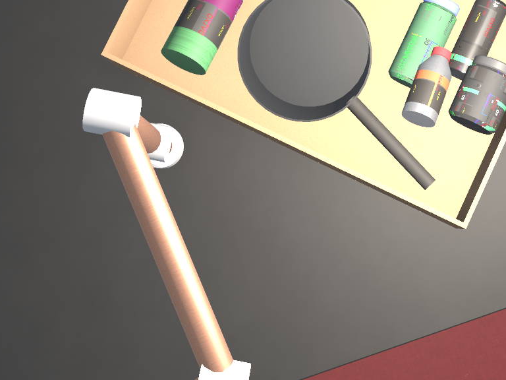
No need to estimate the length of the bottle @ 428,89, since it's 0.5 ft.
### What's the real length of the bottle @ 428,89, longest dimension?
0.5 ft.

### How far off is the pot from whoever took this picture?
About 7.3 ft.

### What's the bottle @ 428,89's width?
About 0.2 ft.

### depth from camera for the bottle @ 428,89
About 6.9 ft.

